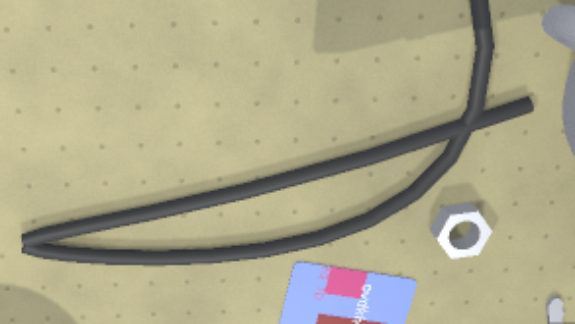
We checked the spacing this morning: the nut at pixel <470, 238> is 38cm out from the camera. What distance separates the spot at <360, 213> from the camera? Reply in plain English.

The distance between the lens and the spot at <360, 213> is 37.4cm.

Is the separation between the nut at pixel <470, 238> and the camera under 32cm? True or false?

False.

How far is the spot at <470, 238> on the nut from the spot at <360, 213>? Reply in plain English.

Measured in 3D, the distance from the spot at <470, 238> on the nut to the spot at <360, 213> is 6.1cm.

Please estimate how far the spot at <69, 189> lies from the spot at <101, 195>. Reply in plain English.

Between the spot at <69, 189> and the spot at <101, 195>, the distance is 1.6cm.

